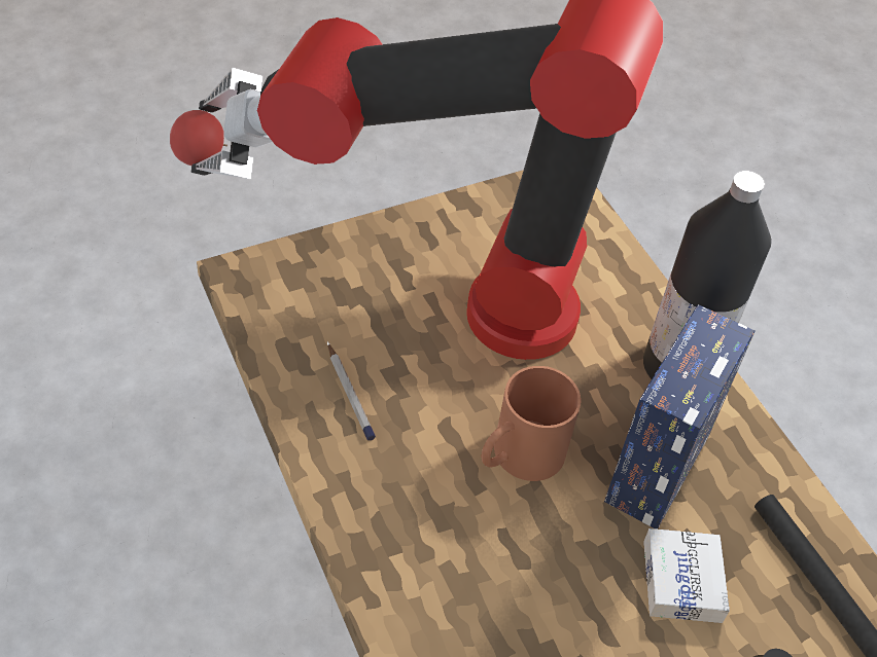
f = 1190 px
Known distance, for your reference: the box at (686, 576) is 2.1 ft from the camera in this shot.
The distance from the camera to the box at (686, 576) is 2.1 ft.
